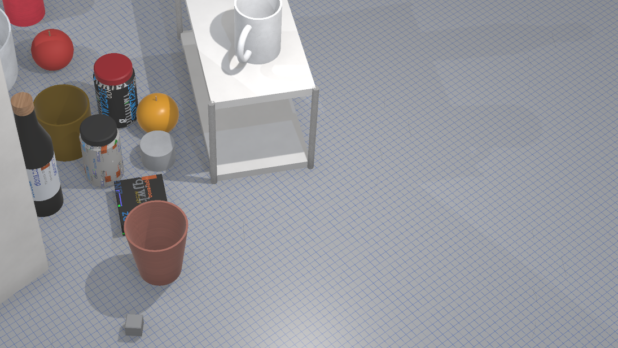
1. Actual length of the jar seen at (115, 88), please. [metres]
About 0.12 meters.
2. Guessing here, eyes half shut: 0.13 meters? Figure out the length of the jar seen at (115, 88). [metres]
About 0.12 meters.
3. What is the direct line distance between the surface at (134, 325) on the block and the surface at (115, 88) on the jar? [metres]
About 0.4 meters.
